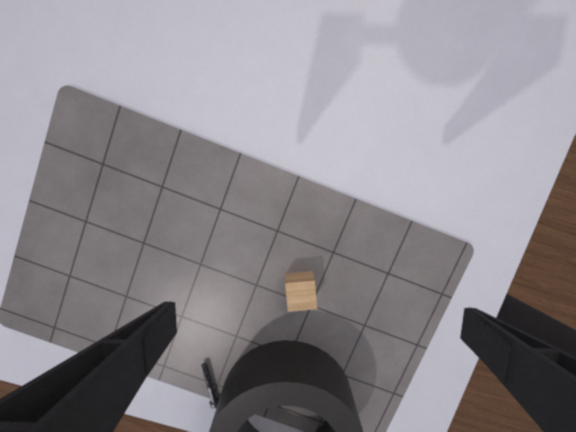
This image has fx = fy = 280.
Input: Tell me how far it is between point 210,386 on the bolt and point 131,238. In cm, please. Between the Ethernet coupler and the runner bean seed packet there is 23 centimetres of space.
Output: 13.6
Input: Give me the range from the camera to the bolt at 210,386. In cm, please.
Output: 23.2
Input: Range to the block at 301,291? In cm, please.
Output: 20.4
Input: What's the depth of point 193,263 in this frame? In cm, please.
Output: 22.4
